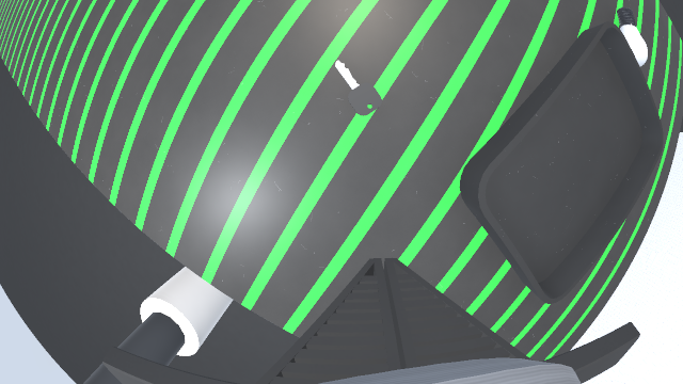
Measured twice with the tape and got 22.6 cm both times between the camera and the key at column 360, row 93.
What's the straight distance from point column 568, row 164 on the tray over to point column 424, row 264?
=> About 19.9 cm.
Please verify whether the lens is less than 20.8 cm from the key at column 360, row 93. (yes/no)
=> No.
